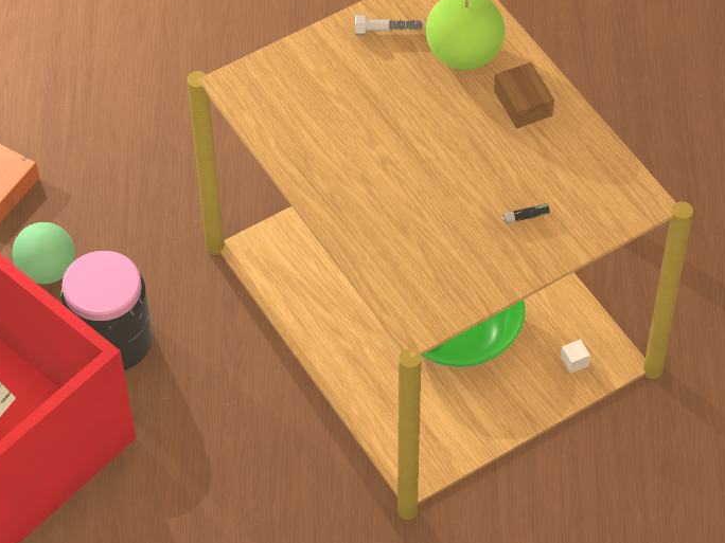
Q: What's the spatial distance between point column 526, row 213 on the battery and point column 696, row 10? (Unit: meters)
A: 0.65
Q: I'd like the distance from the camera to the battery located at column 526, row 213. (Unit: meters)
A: 2.15
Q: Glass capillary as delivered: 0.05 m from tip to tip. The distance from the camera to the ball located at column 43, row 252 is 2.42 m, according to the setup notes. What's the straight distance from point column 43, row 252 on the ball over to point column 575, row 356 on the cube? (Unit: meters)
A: 0.57
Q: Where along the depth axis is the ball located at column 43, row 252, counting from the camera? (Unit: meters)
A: 2.42
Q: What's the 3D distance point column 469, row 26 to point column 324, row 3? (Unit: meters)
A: 0.52
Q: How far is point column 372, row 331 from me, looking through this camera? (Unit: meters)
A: 2.43
